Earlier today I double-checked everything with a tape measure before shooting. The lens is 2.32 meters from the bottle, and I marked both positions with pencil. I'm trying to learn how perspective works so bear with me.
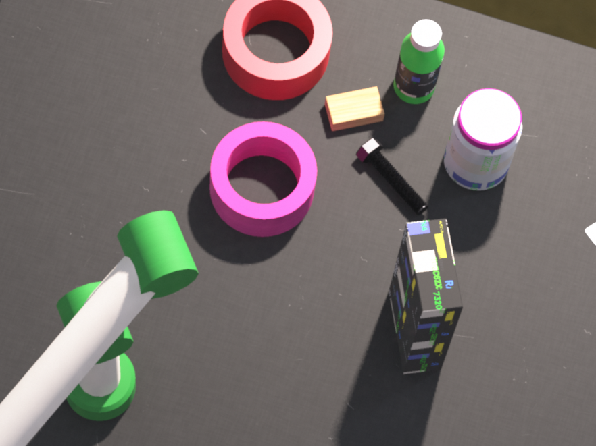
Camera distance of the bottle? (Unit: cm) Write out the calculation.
Distance from the camera = 232.0 cm (given)
Answer: 232.0 cm
